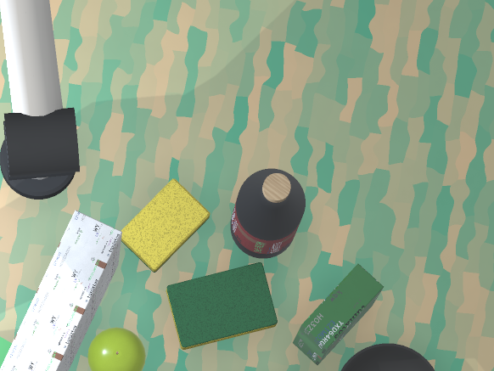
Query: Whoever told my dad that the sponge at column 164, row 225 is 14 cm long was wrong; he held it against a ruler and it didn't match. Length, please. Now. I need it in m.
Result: approximately 0.09 metres
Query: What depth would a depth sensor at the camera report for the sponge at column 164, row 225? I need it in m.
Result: approximately 4.88 metres
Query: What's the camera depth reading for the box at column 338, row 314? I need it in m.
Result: approximately 4.73 metres
